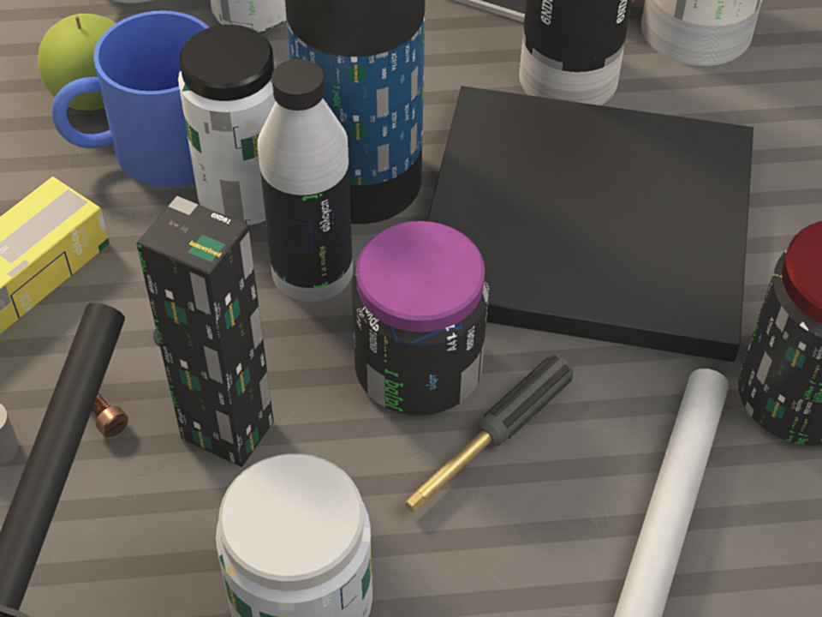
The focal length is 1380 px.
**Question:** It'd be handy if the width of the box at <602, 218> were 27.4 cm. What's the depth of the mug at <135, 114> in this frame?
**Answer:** 93.6 cm

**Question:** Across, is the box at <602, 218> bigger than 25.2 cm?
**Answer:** no

